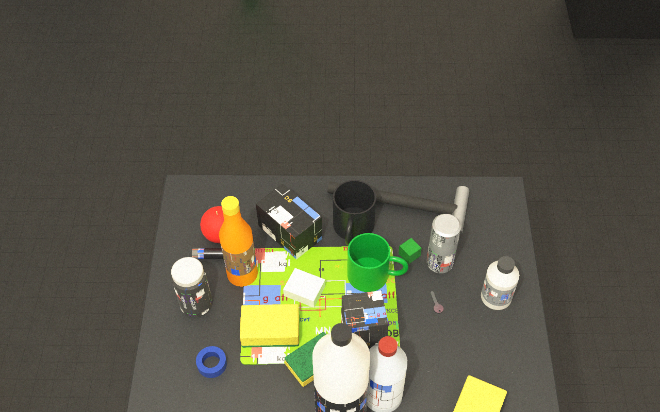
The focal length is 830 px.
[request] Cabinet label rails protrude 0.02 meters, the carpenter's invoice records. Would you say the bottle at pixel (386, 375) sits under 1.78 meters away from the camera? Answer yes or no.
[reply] Yes.
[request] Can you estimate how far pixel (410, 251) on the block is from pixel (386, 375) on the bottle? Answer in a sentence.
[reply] That's roughly 0.34 meters.
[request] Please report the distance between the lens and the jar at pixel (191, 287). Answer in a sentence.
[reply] It's about 1.48 meters away.
